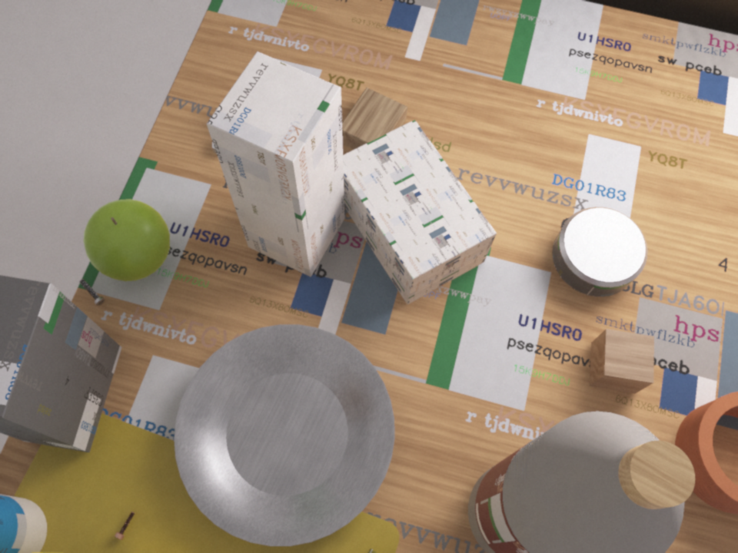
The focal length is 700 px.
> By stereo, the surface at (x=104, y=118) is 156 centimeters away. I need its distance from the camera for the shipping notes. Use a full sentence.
The camera is separated from the surface at (x=104, y=118) by 156 centimeters.
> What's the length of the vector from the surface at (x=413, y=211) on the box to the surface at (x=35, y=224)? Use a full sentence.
Measured point to point, the surface at (x=413, y=211) on the box and the surface at (x=35, y=224) are 112.6 centimeters apart.
